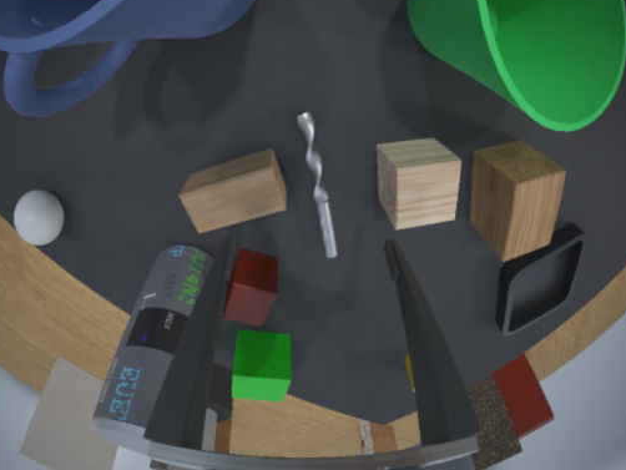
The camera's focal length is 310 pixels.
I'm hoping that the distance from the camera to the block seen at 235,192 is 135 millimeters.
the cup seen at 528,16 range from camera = 103 millimeters
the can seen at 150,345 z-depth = 129 millimeters
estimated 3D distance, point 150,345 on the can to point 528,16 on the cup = 259 millimeters
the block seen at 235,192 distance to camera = 149 millimeters
